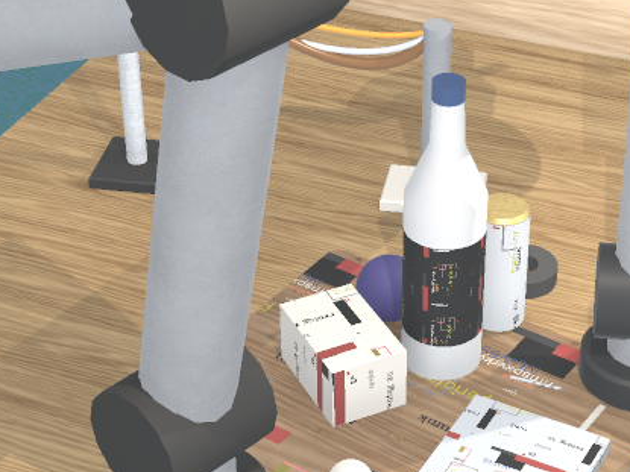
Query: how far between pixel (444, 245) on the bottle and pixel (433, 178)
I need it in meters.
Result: 0.06 m
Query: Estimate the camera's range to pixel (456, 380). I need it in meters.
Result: Roughly 1.59 m.
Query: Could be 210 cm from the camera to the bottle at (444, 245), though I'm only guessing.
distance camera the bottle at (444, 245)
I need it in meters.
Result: The bottle at (444, 245) sits about 1.5 m away.
